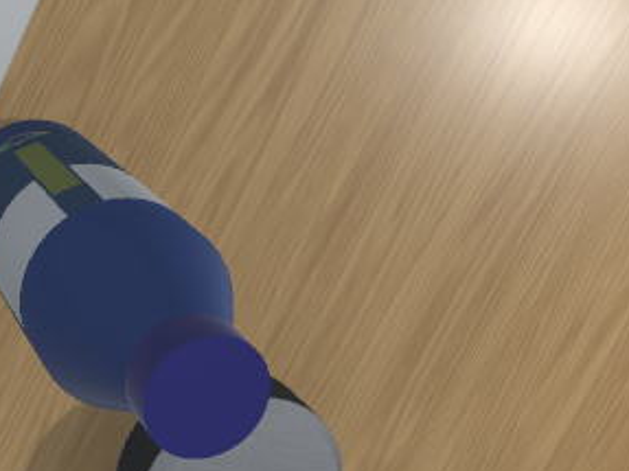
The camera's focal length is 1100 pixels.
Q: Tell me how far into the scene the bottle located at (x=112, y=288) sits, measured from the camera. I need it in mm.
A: About 254 mm
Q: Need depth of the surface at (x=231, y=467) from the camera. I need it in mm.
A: About 401 mm
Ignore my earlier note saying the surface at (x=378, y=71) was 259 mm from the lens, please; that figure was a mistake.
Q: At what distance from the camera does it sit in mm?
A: About 419 mm
